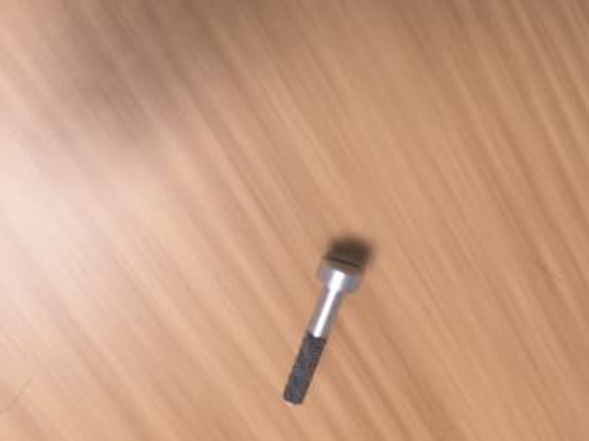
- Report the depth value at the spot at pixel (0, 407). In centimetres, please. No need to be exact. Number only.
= 17
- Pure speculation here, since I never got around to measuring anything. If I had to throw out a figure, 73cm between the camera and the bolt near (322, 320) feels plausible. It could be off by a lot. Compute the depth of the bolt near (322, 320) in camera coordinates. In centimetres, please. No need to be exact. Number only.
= 15
